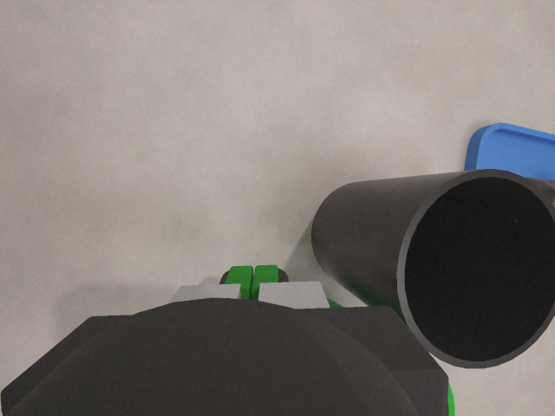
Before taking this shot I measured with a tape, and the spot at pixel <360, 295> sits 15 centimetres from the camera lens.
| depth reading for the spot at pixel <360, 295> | 15 centimetres |
